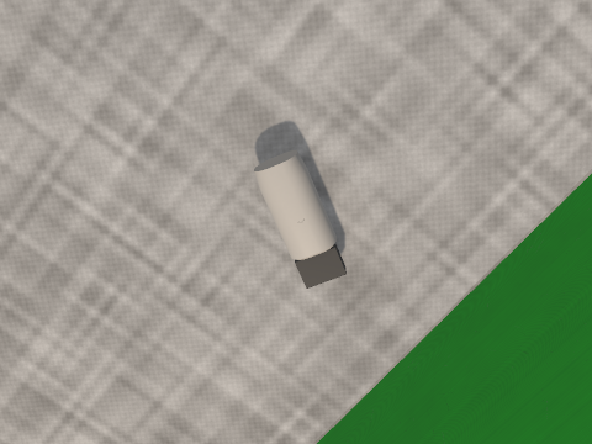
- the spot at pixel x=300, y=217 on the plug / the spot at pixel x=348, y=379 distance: 7 cm
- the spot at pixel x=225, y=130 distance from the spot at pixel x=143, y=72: 3 cm
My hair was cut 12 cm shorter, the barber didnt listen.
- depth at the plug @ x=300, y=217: 19 cm
